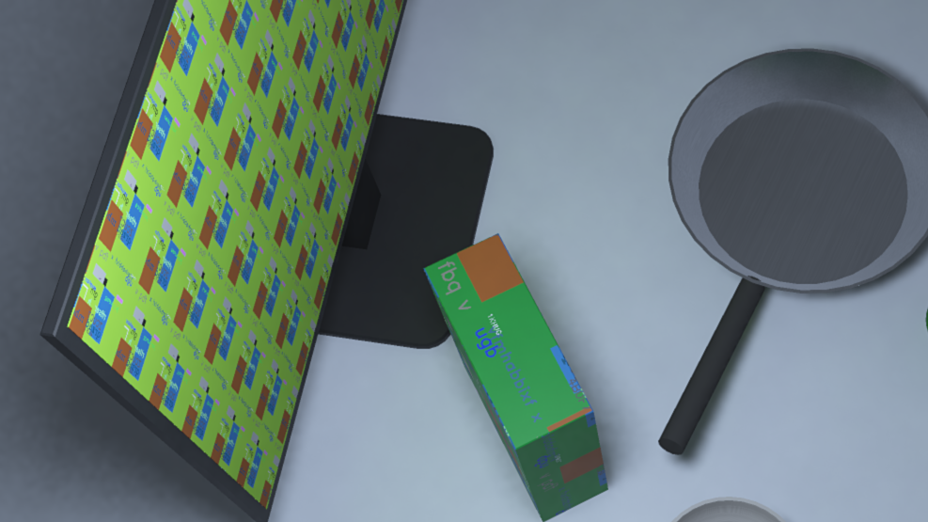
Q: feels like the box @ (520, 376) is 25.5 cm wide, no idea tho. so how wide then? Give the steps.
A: Distance: about 96.4 cm
Opposite edges: (479, 397), (563, 355)
Apparent size = sqrt((563 - 479)^2 + (397 - 355)^2) = 94 px
Focal length: about 1370 px
Real size = distance * apparent size / focal length = 96.4 * 94 / 1370 = 6.6 cm
